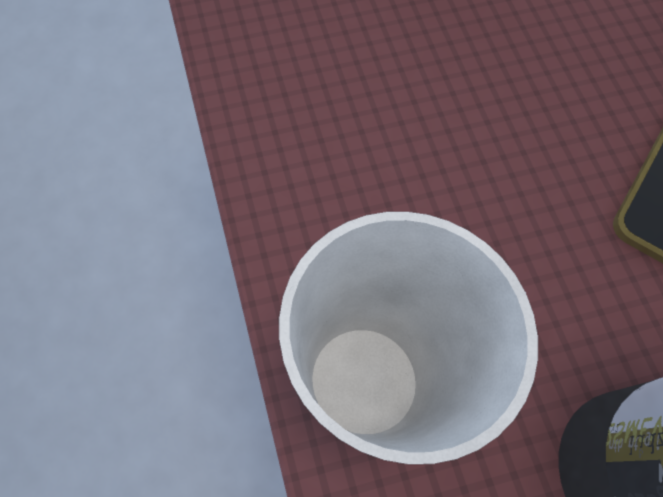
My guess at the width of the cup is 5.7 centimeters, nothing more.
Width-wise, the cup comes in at 7.7 centimeters.
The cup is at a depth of 25.2 centimeters.
